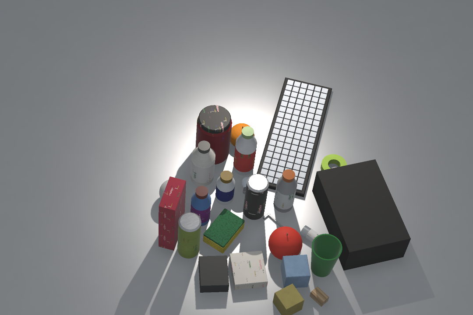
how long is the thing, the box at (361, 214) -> 0.25 m
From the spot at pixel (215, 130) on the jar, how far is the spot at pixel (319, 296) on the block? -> 0.47 m
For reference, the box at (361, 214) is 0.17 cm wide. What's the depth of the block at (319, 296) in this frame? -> 2.37 m
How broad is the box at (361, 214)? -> I think there's been a mix-up: it looks like 0.17 m, not 0.17 cm.
